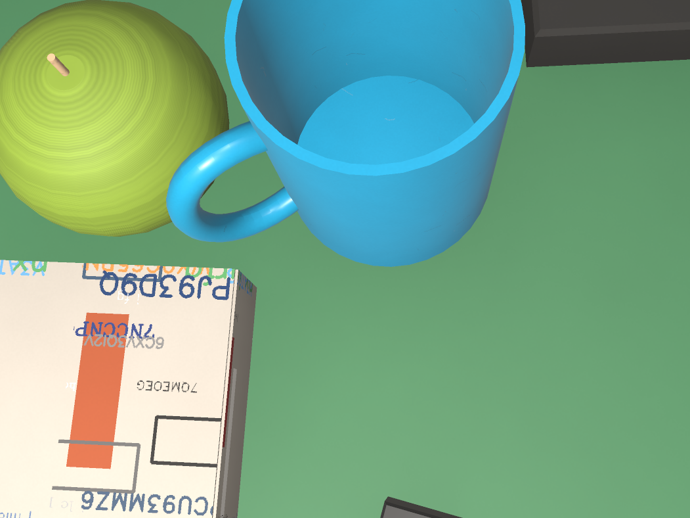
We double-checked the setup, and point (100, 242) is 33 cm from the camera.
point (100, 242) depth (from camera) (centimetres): 33
